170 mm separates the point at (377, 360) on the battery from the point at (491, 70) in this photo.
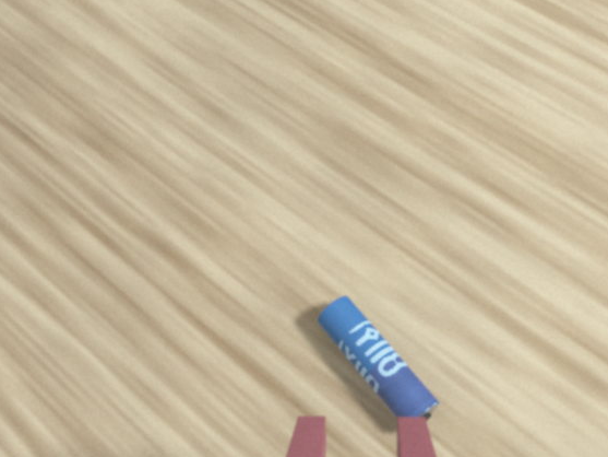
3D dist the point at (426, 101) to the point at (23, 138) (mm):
239
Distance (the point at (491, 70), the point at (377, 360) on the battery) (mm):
170
